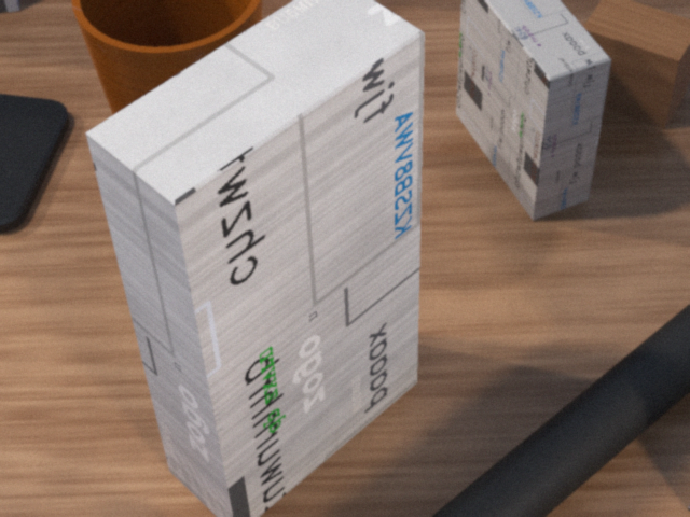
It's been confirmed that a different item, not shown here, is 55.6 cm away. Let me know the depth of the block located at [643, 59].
about 57.7 cm
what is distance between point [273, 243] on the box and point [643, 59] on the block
about 25.5 cm
